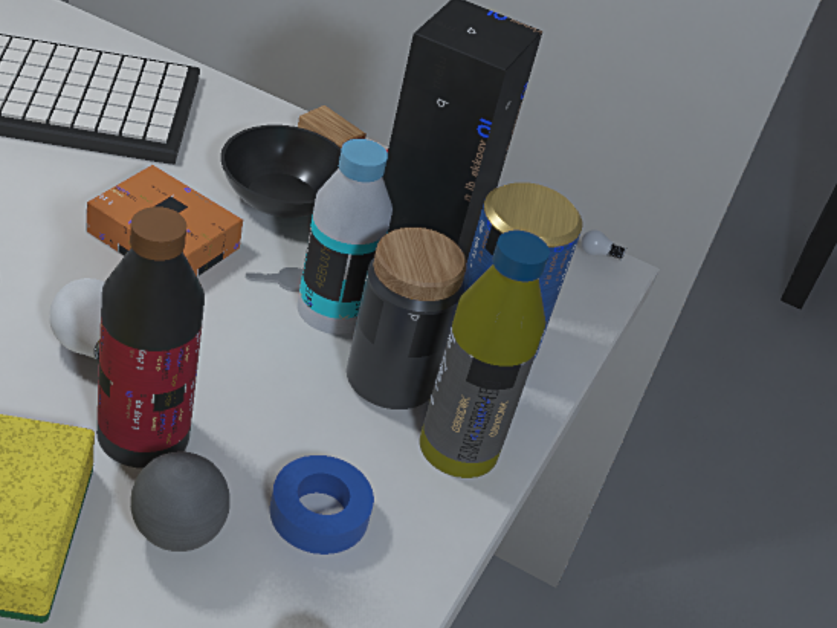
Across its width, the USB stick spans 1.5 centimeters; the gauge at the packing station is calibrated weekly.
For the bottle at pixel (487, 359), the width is 5.1 centimeters.
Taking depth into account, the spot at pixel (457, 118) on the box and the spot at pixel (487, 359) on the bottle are 19.2 centimeters apart.
